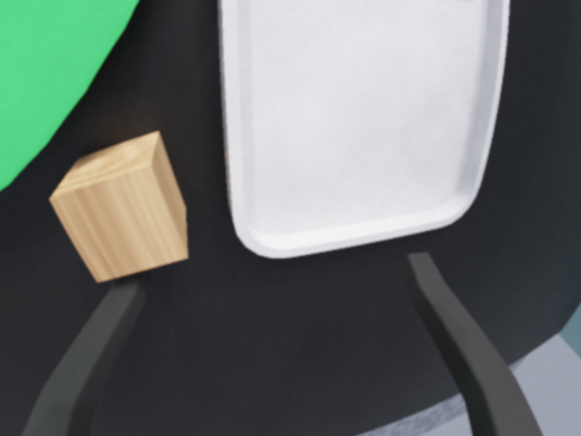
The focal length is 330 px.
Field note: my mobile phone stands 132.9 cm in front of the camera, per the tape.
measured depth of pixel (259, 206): 13.5 cm
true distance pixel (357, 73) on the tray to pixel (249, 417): 26.5 cm
